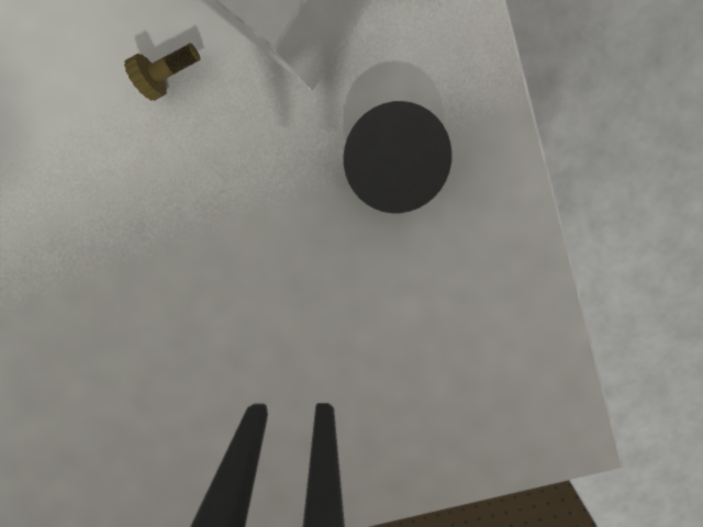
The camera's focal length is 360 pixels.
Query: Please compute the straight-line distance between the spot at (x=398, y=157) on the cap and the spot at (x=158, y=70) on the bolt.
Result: about 4.6 inches
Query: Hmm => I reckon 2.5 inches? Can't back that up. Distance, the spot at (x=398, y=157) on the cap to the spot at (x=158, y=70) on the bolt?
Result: about 4.6 inches
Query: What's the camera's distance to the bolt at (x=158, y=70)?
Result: about 6.6 inches
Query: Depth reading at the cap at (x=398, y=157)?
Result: about 6.3 inches
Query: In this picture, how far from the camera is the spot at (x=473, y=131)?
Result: about 7 inches
